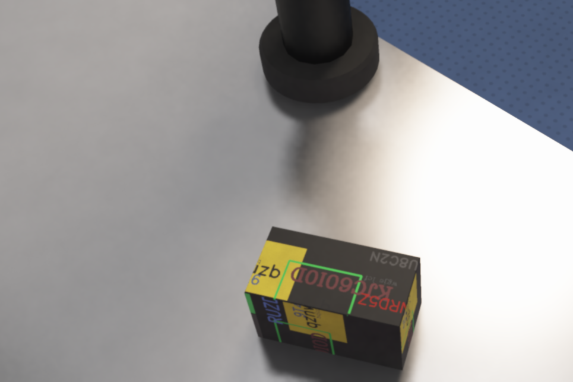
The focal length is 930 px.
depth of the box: 742 millimeters
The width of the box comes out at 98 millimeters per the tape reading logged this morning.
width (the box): 98 millimeters
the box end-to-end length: 142 millimeters
